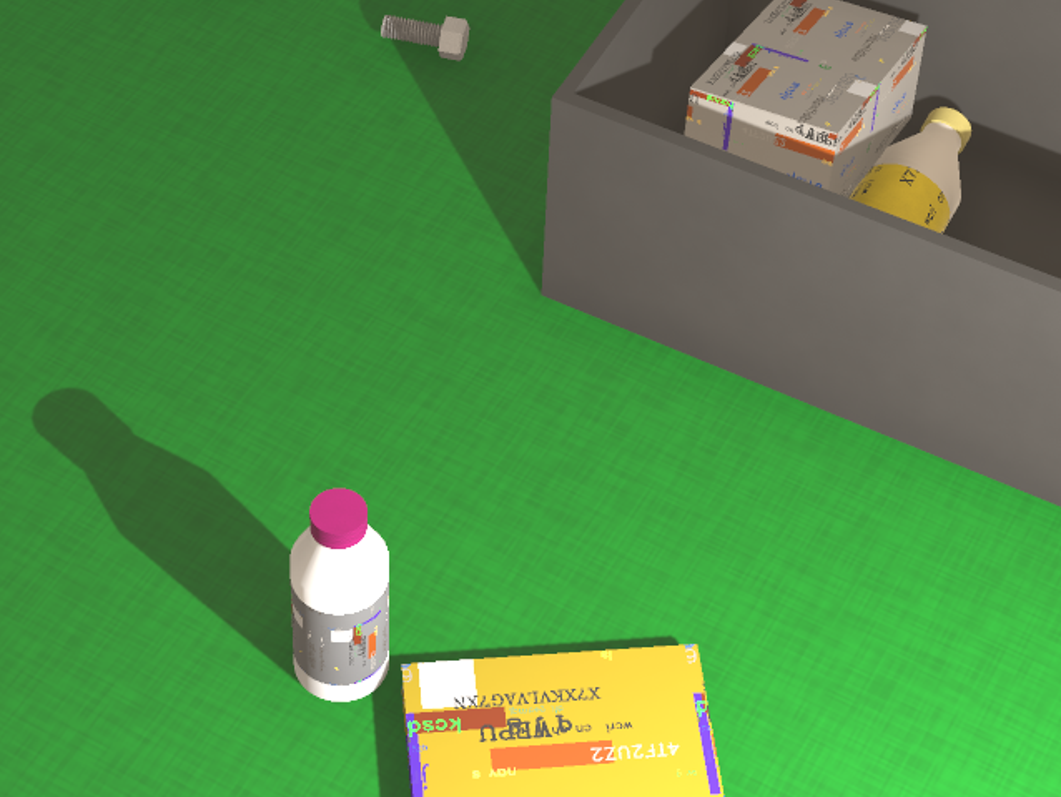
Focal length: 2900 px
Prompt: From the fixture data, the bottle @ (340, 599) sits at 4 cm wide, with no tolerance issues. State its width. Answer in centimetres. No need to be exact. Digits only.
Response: 4

